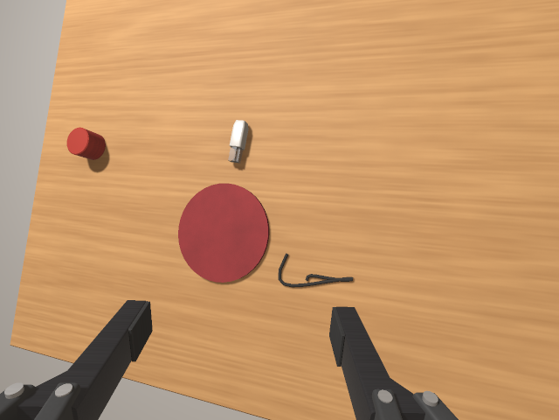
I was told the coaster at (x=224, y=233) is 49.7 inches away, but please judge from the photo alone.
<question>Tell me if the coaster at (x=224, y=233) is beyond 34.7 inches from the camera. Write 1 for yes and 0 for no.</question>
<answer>0</answer>
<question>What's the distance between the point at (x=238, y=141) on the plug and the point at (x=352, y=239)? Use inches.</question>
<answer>6</answer>
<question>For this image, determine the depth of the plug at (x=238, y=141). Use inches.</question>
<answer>12.7</answer>
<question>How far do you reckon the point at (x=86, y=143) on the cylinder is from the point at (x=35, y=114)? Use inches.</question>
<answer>67.2</answer>
